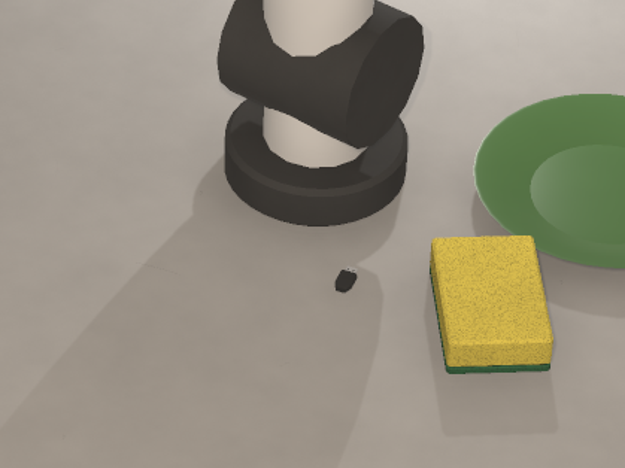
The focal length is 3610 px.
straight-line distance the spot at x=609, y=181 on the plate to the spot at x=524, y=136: 0.07 metres
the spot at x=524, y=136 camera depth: 2.63 metres
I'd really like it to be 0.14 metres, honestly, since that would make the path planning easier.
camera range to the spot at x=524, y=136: 2.63 metres
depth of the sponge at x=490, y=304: 2.47 metres
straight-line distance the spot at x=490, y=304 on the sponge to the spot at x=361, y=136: 0.16 metres
